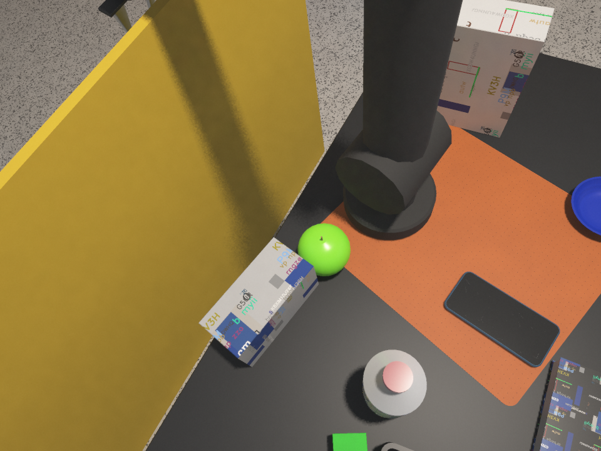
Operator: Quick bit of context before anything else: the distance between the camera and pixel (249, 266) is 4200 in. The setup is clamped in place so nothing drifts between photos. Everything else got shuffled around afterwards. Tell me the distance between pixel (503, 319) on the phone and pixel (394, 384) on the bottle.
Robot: About 9.6 in, straight-line.
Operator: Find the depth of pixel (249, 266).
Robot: About 23.4 in, going by the photo. Is 4200 in a typo?
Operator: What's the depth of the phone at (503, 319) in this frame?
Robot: The depth is 23.3 in.
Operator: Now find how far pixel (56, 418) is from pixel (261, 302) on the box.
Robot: Approximately 20.2 in.
